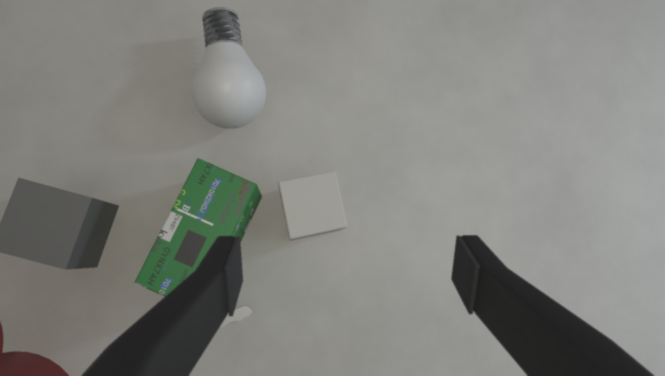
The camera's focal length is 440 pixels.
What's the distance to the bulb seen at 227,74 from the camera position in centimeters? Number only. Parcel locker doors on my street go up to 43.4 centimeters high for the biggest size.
28.3
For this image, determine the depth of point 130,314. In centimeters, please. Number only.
30.3
